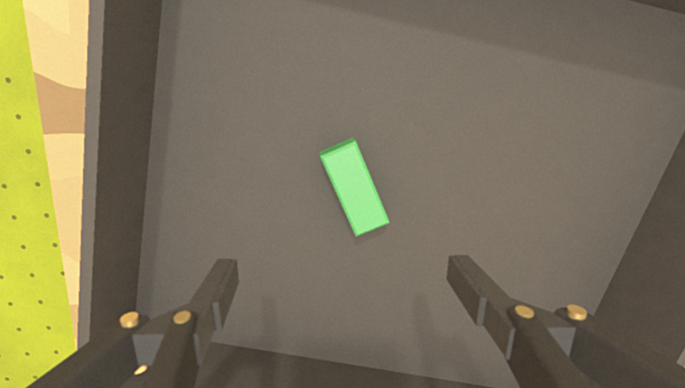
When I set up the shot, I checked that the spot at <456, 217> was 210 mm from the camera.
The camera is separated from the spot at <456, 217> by 210 mm.
